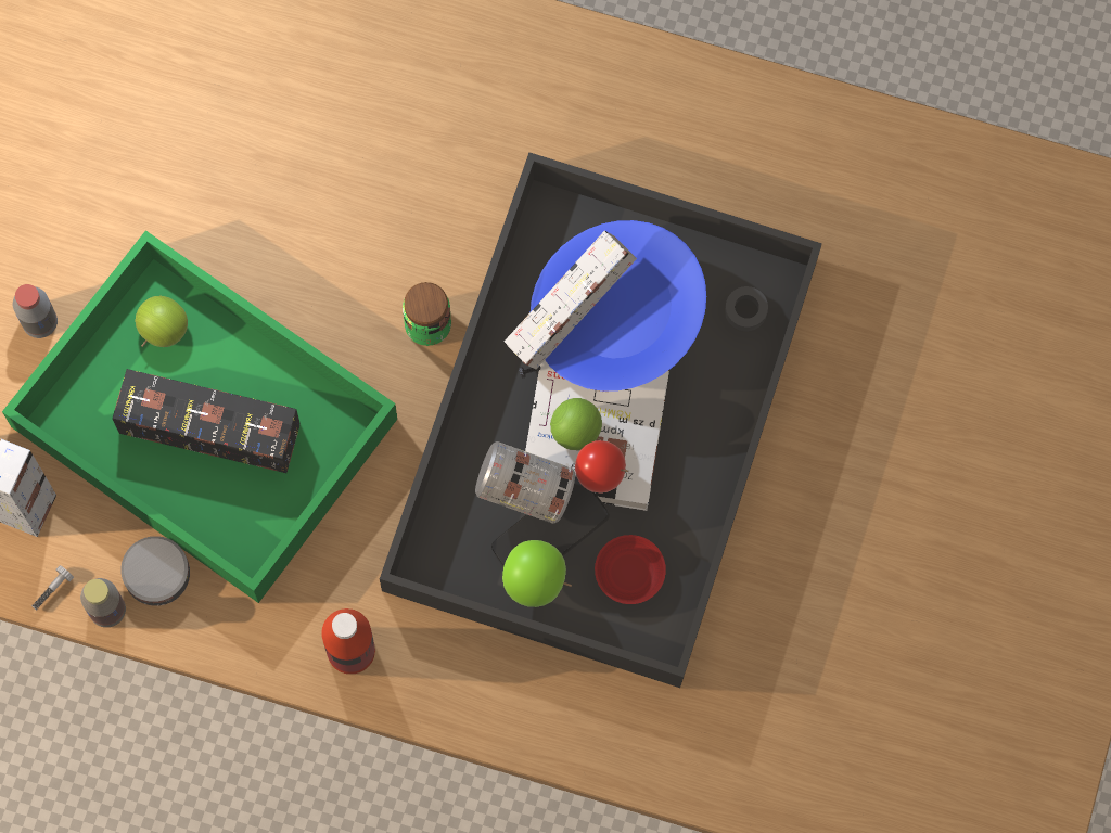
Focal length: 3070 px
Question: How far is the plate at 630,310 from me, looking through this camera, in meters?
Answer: 3.95

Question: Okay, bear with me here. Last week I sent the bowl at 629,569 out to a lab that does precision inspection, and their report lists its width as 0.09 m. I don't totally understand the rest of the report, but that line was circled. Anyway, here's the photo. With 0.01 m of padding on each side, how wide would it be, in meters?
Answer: 0.11

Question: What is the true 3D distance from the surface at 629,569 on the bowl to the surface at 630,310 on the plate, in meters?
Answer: 0.34

